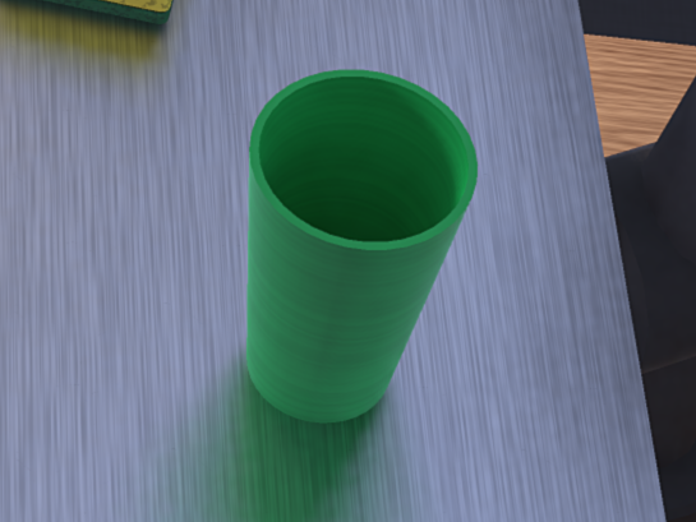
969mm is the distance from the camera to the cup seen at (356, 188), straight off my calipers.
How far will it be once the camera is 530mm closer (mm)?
439mm

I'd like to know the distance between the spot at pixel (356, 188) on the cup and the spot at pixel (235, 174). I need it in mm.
approximately 95mm

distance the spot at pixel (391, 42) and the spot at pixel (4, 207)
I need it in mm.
approximately 178mm

